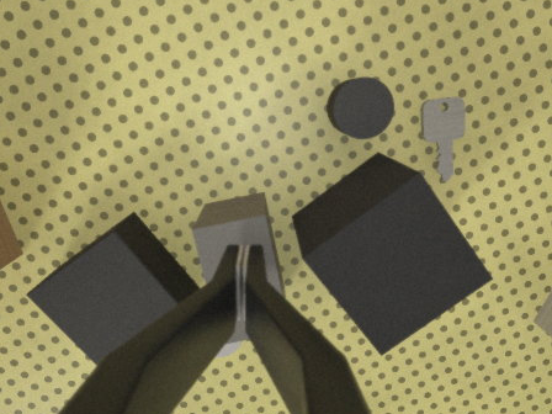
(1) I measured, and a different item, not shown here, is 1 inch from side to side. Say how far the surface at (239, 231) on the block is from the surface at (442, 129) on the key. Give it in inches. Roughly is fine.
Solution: 4
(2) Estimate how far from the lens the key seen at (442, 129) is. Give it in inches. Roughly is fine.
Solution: 7
